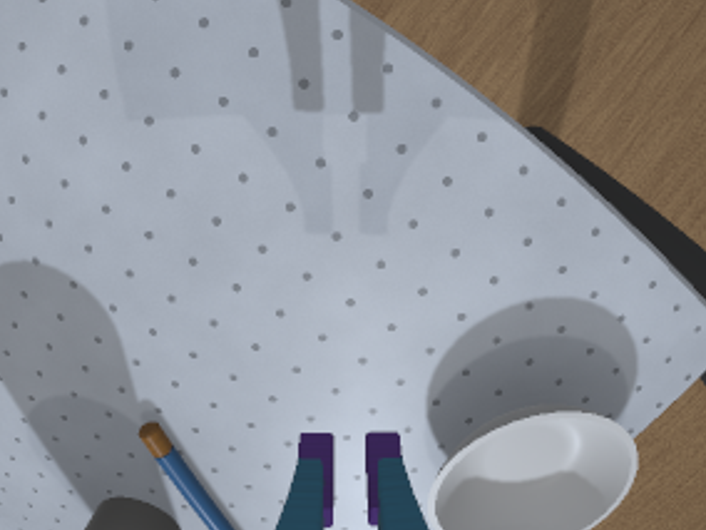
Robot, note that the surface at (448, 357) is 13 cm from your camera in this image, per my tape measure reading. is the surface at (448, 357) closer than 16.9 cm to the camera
yes
